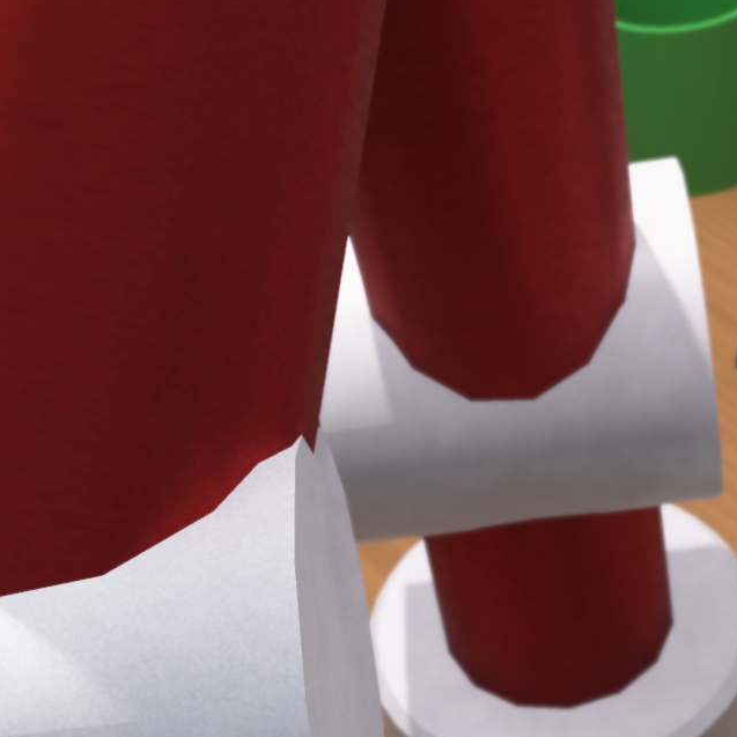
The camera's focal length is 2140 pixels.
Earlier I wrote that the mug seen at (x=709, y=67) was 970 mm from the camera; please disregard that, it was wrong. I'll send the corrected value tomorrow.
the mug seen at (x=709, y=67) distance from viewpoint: 840 mm
